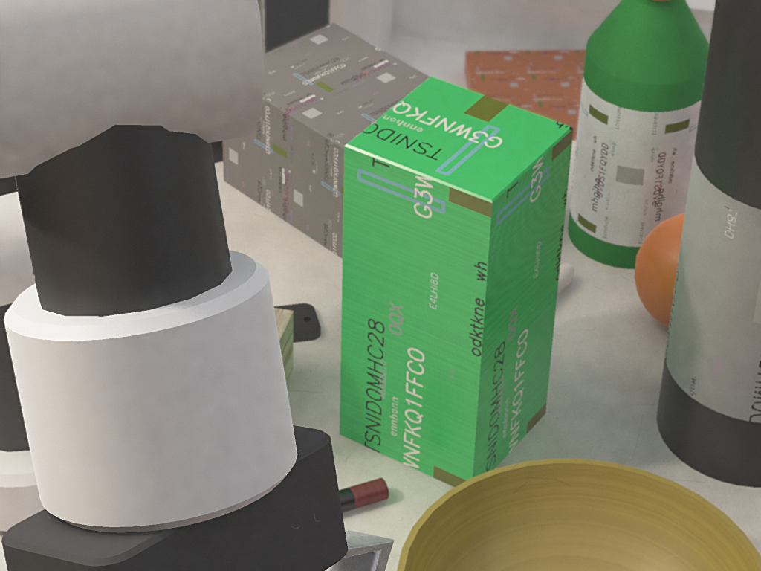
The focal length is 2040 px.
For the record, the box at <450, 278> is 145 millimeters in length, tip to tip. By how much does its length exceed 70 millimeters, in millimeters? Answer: 75
